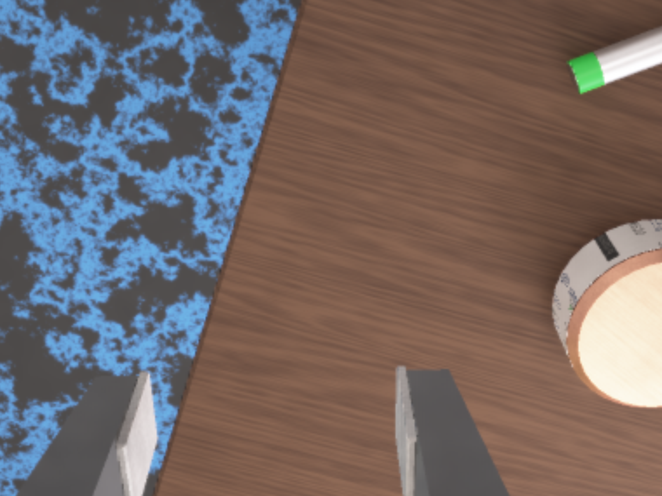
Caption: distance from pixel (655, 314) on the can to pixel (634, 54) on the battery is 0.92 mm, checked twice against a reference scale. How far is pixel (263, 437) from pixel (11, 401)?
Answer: 886 mm
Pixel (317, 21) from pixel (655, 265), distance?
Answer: 174 mm
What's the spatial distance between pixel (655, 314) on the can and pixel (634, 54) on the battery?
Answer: I think there's been a mix-up: it looks like 113 mm, not 0.92 mm.
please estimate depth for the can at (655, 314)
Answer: 349 mm
